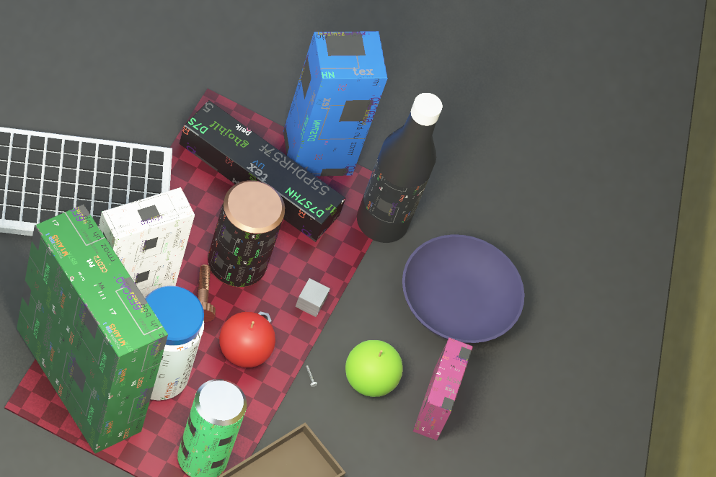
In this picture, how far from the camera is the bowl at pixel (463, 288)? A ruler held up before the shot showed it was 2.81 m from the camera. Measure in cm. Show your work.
Depth = 281.0 cm (from the question)
There's nothing to calculate: the depth is 281.0 cm.
